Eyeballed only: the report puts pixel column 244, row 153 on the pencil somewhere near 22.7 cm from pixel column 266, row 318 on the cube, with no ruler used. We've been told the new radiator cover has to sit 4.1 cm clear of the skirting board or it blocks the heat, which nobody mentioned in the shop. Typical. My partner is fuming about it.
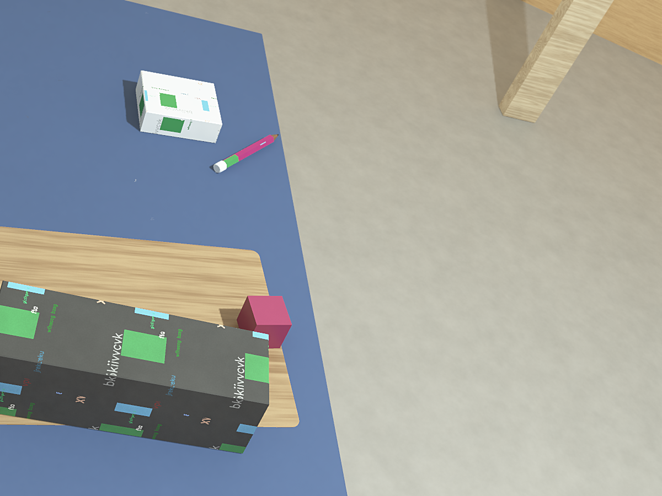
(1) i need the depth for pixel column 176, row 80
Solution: 100.4 cm
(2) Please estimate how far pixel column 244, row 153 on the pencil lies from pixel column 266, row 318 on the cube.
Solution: 25.7 cm
